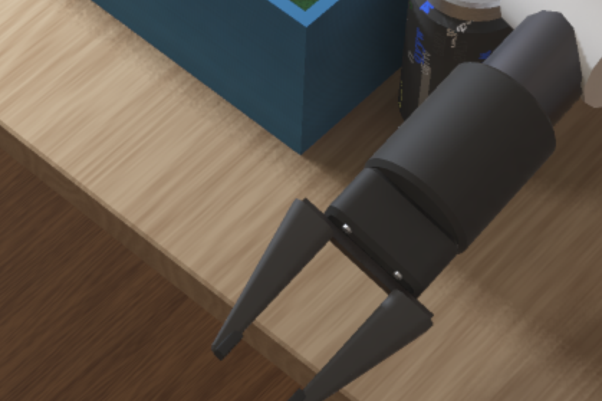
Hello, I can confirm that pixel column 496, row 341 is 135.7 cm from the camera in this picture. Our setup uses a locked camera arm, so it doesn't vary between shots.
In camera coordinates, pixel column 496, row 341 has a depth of 135.7 cm.
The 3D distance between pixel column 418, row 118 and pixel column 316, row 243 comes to 10 cm.
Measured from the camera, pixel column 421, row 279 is 119.6 cm away.
